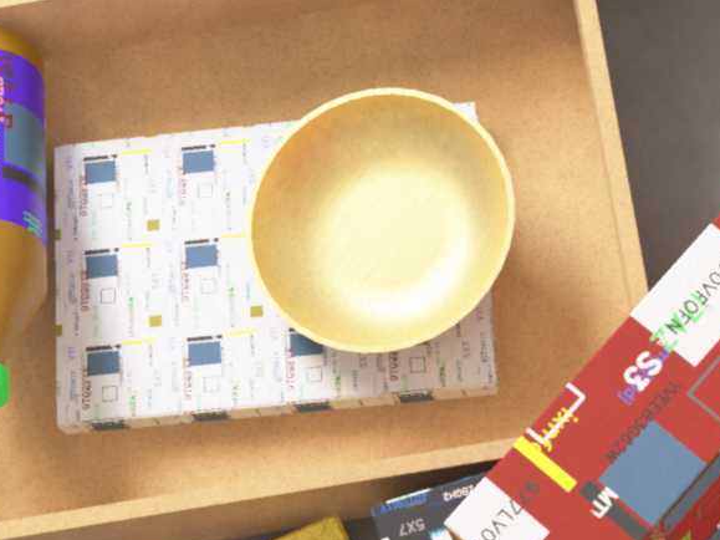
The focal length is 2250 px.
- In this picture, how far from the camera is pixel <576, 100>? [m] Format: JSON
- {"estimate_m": 1.23}
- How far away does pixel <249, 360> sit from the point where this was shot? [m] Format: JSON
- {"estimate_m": 1.19}
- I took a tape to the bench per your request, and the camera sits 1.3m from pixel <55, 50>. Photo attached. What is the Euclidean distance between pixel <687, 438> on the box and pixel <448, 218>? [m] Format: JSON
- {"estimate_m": 0.38}
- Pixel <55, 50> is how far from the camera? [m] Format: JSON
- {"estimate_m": 1.3}
